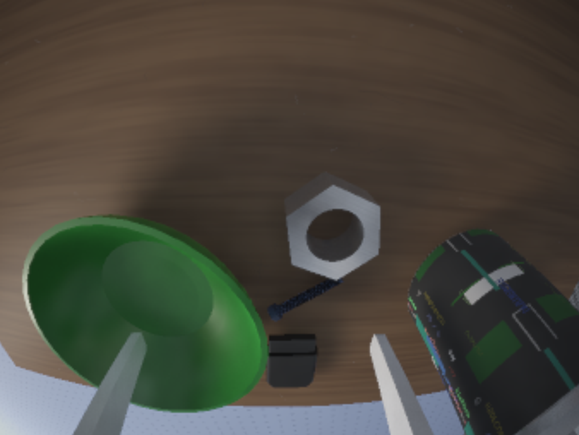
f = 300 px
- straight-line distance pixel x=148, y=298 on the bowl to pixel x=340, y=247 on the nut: 10.8 cm
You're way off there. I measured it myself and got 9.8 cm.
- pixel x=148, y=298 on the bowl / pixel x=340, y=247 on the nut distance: 9.8 cm
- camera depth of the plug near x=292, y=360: 15.1 cm
